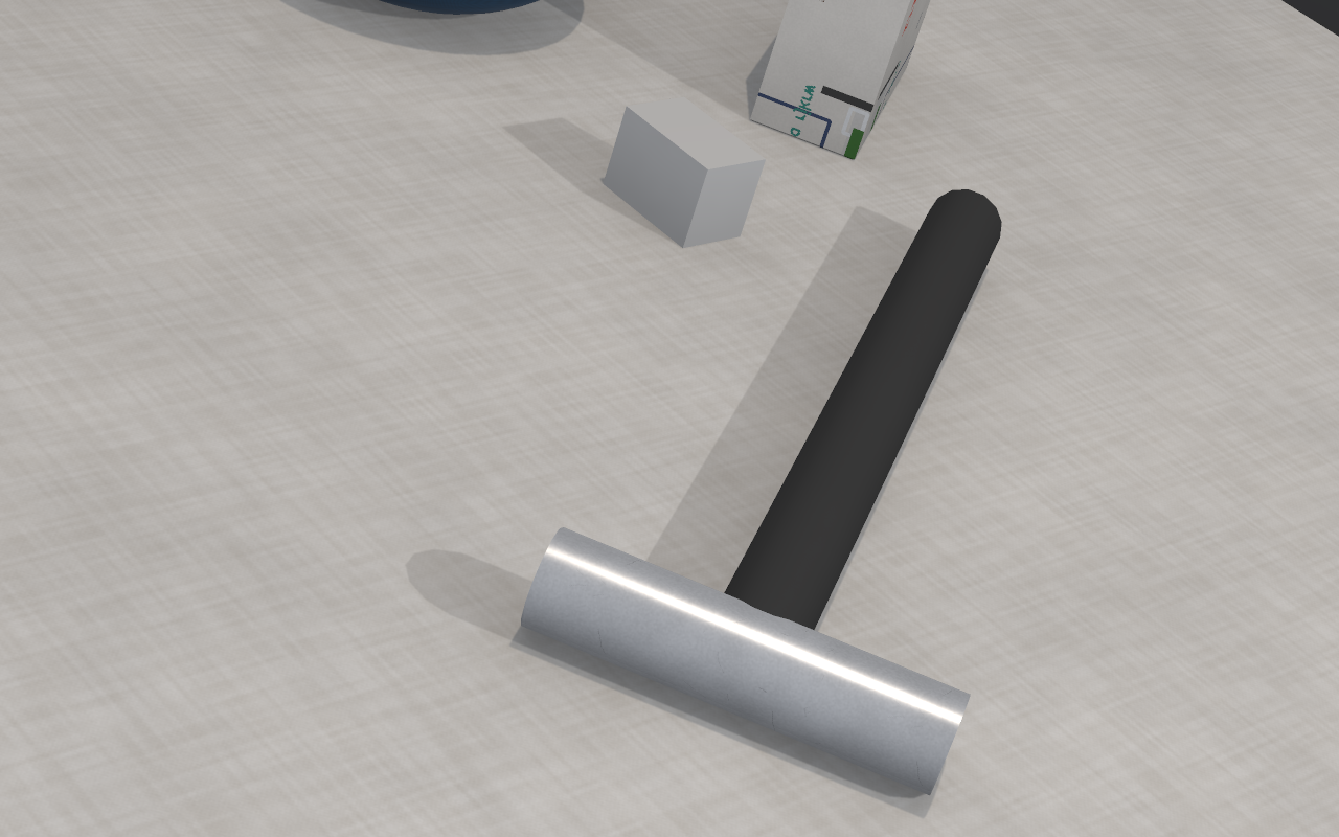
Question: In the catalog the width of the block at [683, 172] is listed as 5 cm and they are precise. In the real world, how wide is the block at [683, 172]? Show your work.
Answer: Actual size = 5.0 cm (your figure)
No estimate is needed, so the answer is 5.0 cm.
